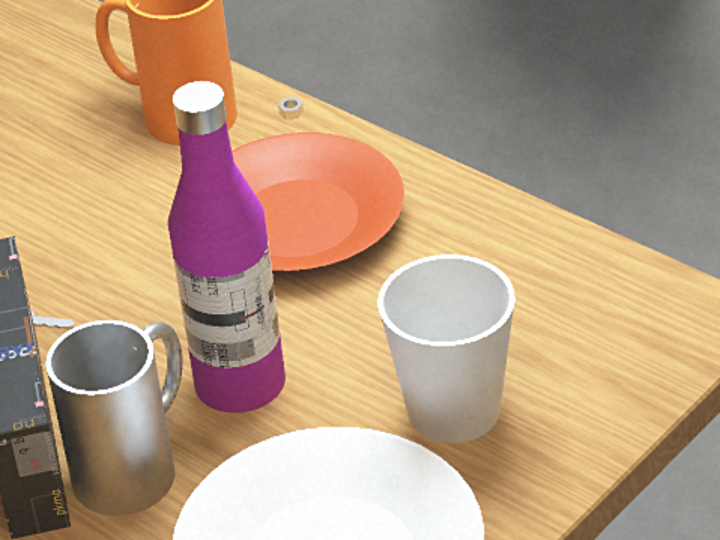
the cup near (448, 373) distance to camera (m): 1.4
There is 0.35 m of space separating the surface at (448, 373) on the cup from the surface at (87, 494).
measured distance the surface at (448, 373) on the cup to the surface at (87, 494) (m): 0.35
